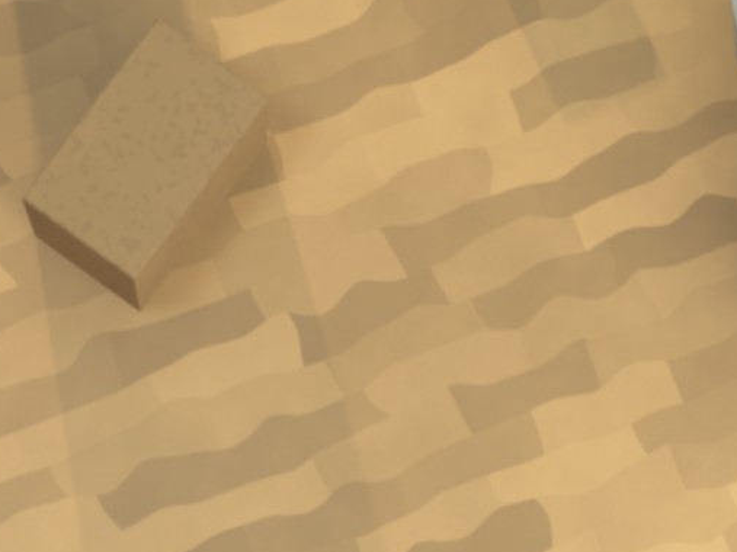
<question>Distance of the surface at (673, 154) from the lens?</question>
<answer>~4.5 ft.</answer>
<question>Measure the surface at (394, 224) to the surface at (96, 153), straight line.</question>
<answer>~0.5 ft.</answer>
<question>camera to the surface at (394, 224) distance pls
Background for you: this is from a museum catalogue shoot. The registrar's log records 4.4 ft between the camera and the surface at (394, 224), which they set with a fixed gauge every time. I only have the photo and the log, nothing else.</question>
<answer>4.4 ft.</answer>
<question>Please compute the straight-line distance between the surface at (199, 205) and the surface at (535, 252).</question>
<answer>~0.5 ft.</answer>
